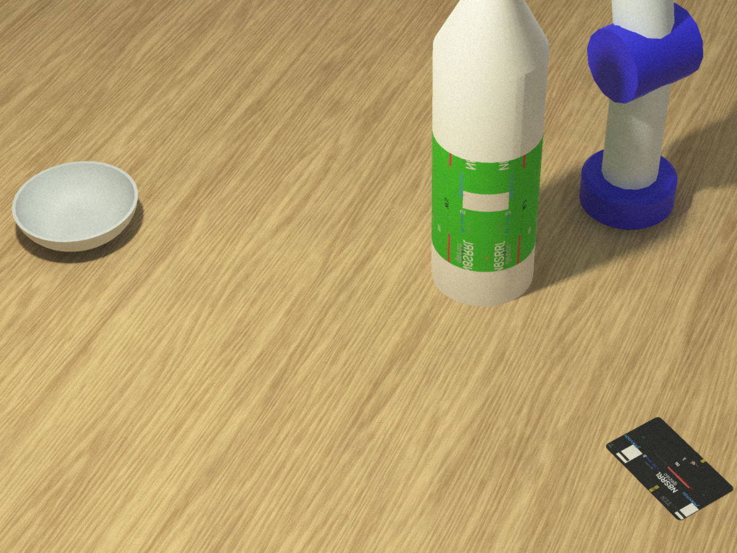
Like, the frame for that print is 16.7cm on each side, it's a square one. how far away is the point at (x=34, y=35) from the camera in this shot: 154.1cm.
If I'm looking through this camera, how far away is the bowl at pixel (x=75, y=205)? 132.7cm.
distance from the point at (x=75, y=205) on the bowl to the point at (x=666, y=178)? 53.5cm.
